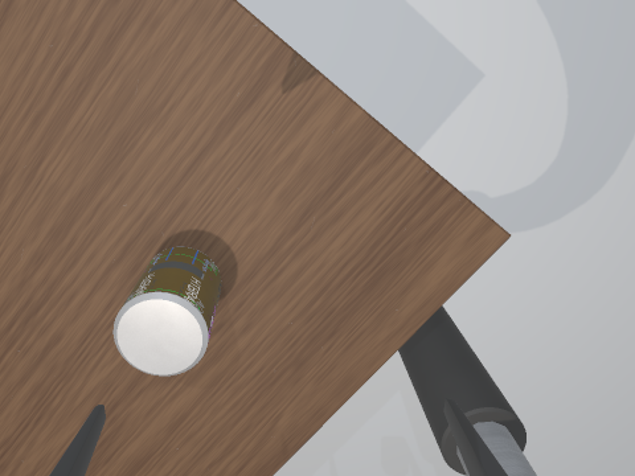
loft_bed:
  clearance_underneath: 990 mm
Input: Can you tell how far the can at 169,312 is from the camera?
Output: 387 mm
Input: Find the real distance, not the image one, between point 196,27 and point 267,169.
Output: 134 mm
